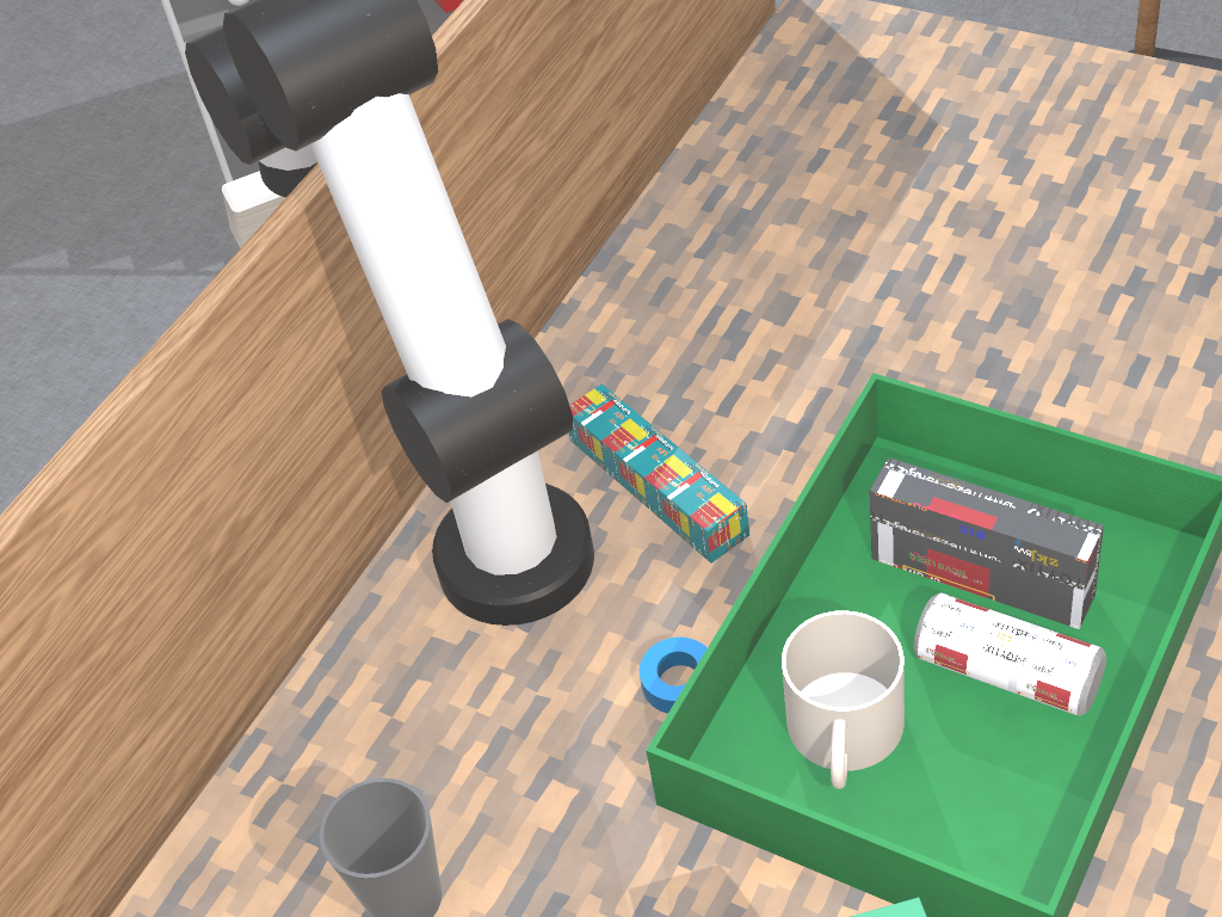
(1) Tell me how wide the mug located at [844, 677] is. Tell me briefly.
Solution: Somewhere near 0.09 metres.
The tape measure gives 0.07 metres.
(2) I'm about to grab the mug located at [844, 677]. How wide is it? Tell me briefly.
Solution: 0.07 metres
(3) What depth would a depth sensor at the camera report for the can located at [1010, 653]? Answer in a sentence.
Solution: The depth is 1.11 metres.
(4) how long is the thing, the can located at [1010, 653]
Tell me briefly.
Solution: 0.11 metres end to end.
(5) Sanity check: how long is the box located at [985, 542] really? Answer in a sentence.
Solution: It's 0.15 metres long.
